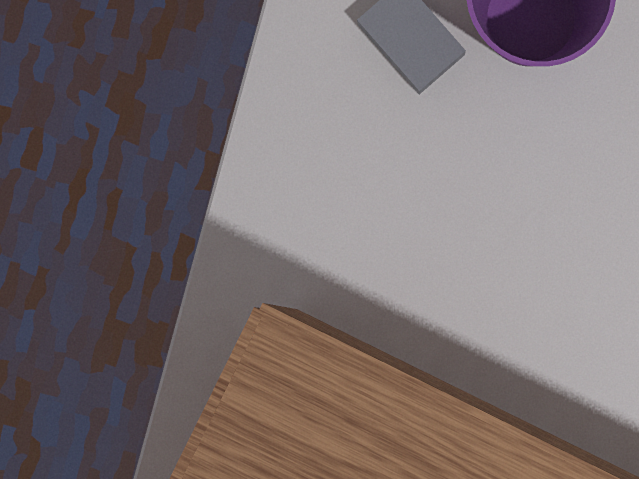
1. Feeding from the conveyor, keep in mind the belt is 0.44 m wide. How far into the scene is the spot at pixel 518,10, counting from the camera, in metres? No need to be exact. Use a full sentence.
Measured from the camera, the spot at pixel 518,10 is 1.29 m away.
